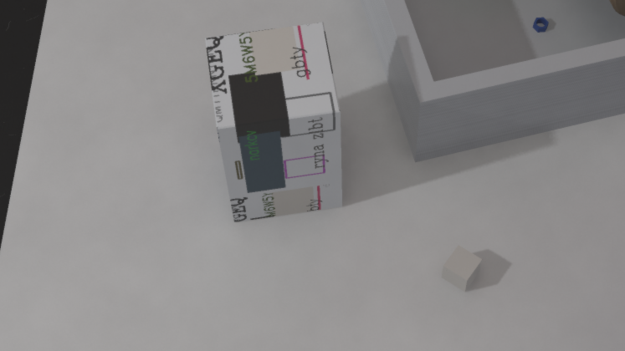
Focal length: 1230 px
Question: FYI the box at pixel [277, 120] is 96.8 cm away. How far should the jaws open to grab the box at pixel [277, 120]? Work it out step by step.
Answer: Distance = 96.8 cm (your figure)
Opposite edges: (217, 130), (340, 112)
Size in pixels = √((340 - 217)² + (130 - 112)²) = 124 px
True size = distance × size in pixels / focal length = 96.8 × 124 / 1230 = 9.8 cm
